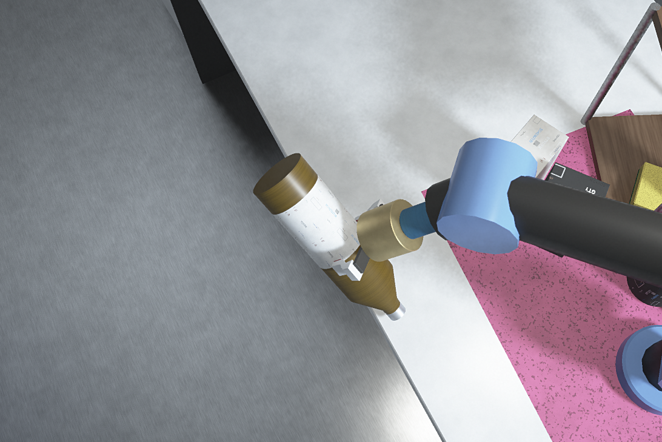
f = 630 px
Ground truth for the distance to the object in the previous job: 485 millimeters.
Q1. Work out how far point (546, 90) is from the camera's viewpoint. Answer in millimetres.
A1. ~1197 millimeters

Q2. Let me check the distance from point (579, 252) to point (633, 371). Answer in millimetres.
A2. ~356 millimeters

